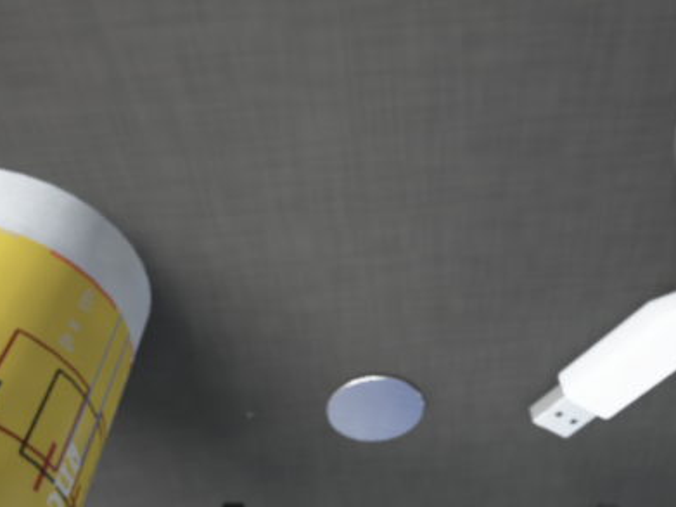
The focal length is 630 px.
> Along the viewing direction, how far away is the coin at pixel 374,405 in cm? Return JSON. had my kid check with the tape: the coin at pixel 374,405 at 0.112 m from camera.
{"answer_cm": 11.2}
